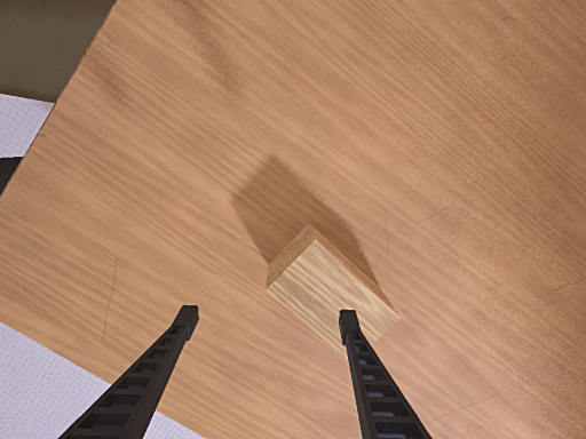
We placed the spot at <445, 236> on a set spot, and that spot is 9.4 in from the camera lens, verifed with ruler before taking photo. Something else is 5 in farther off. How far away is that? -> 14.4 in
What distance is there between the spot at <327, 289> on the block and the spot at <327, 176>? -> ~2.8 in
